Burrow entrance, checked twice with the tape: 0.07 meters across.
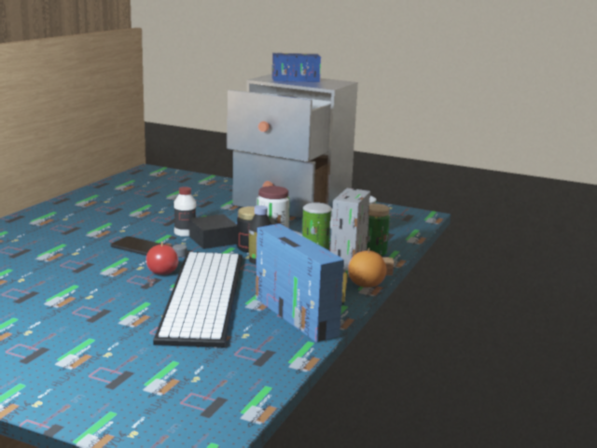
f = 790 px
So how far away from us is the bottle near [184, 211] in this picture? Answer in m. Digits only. 1.96
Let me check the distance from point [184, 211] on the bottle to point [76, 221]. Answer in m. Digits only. 0.31
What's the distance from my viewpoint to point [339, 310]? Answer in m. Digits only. 1.47
